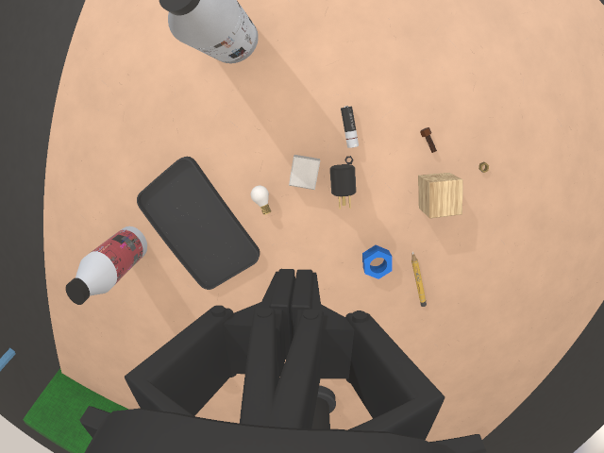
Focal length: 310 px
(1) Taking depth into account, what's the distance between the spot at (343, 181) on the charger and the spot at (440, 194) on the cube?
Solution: 11.9 cm
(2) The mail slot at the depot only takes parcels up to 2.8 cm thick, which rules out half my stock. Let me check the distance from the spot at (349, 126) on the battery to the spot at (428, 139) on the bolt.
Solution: 10.4 cm
